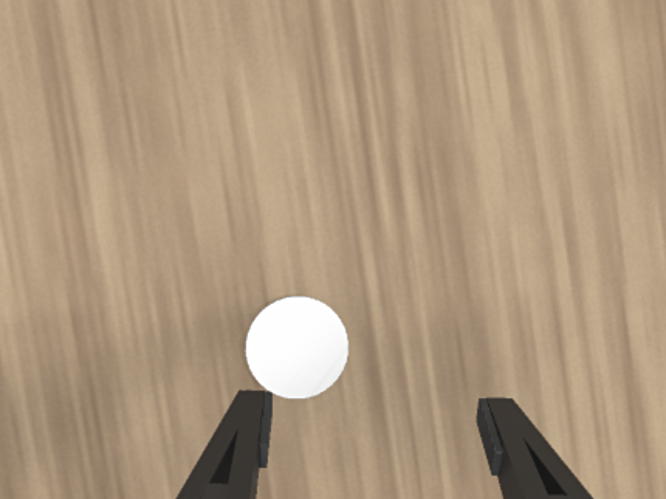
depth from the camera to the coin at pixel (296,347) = 18.5 centimetres
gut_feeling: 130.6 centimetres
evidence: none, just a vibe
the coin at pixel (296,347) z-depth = 18.5 centimetres
